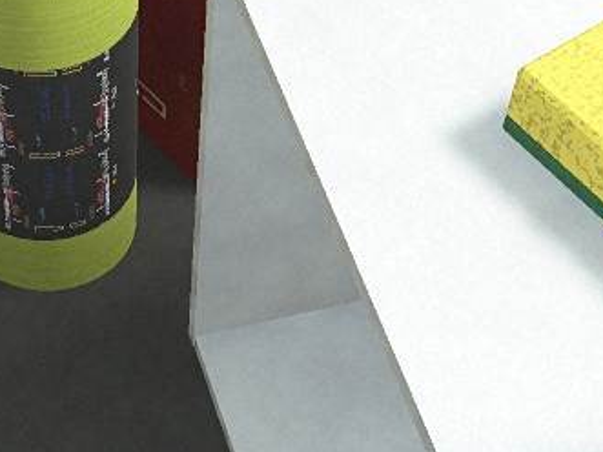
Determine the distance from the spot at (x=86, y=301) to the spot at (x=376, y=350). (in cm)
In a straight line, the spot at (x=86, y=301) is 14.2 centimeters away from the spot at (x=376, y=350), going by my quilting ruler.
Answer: 14.2 centimeters.
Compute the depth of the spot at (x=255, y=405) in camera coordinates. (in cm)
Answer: 77.5 centimeters.
